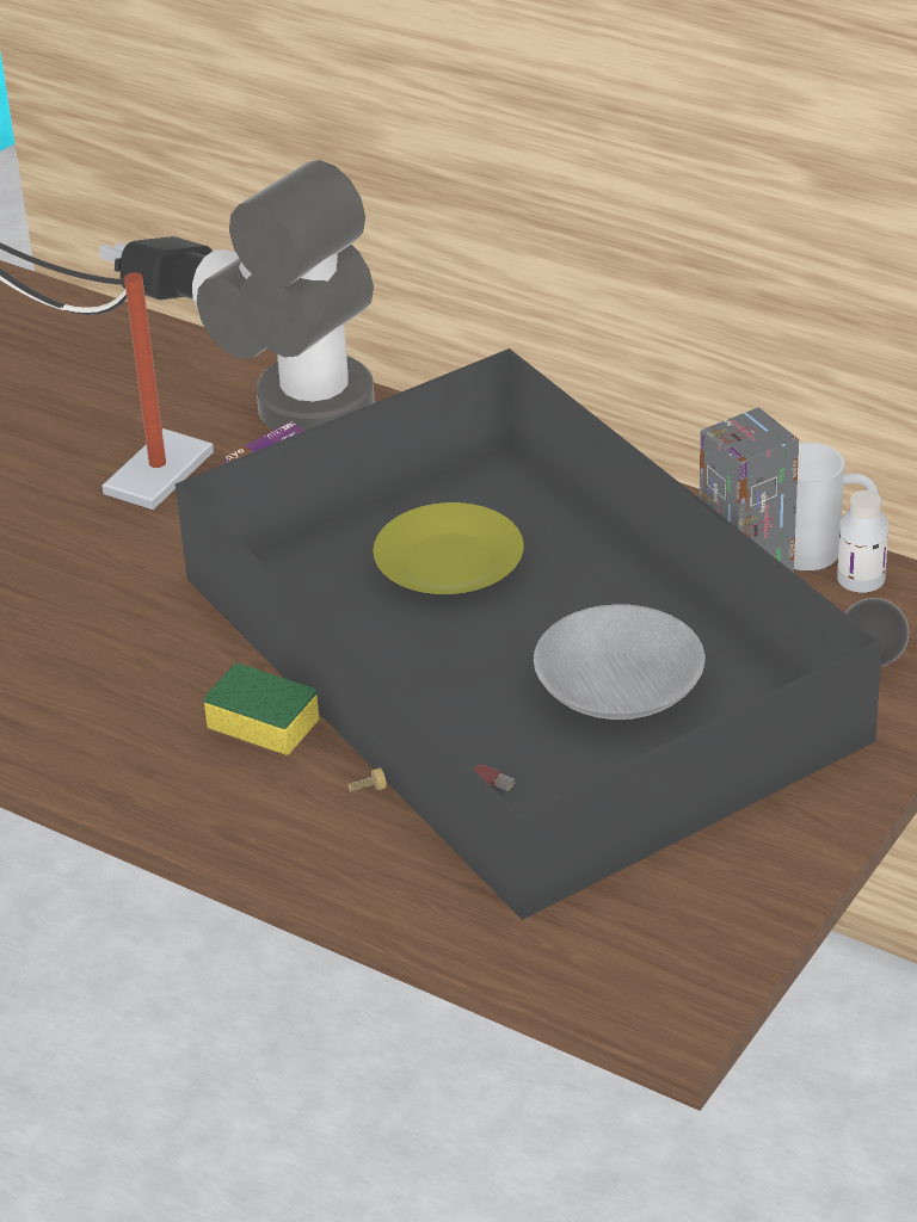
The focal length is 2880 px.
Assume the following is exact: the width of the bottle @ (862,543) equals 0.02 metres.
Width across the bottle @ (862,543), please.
0.02 metres
